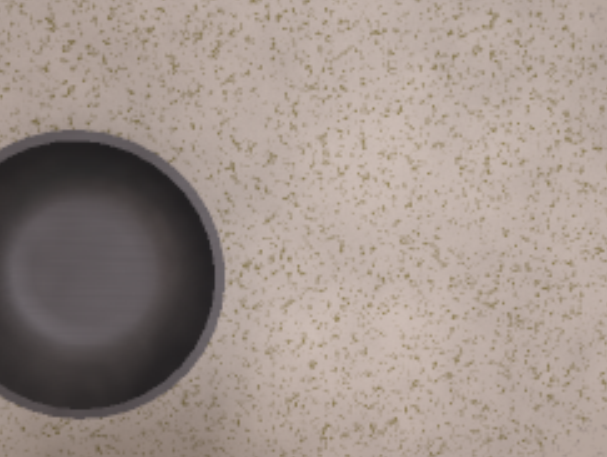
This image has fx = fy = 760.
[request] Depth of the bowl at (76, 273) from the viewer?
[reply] About 232 millimetres.
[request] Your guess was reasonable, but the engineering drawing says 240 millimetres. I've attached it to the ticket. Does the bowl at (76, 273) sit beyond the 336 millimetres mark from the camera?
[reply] No.
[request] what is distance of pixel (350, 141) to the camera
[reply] About 256 millimetres.
